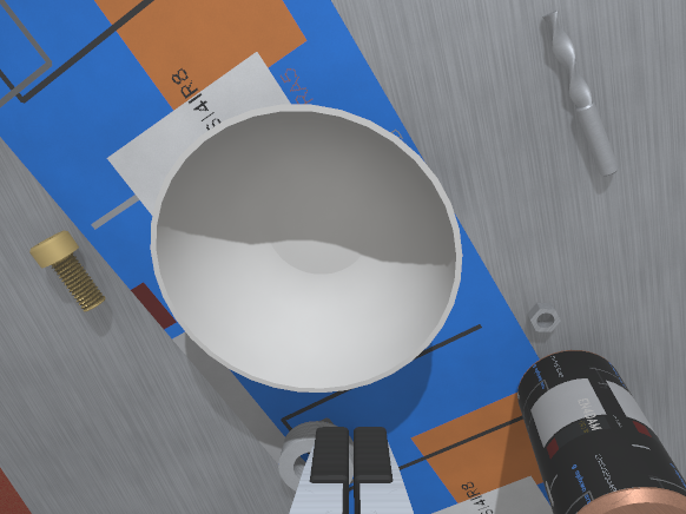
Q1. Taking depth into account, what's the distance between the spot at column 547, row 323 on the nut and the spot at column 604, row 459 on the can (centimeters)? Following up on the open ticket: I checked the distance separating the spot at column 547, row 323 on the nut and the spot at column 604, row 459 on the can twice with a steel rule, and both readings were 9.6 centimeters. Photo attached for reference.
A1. 9.6 centimeters, as you mentioned.

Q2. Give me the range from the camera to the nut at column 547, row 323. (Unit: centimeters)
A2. Depth: 34.3 centimeters.

